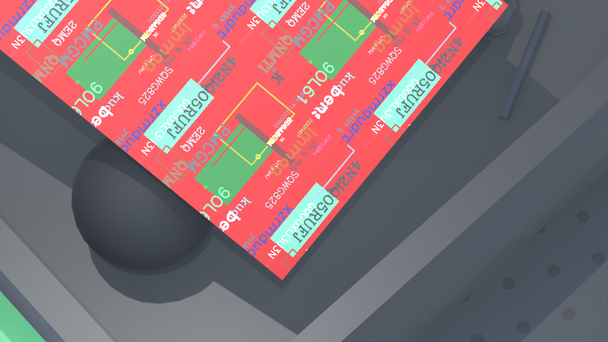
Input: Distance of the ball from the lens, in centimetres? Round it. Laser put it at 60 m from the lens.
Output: 60 m can't be right. It looks like about 60 cm.
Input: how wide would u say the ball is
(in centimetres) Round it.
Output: 5 cm
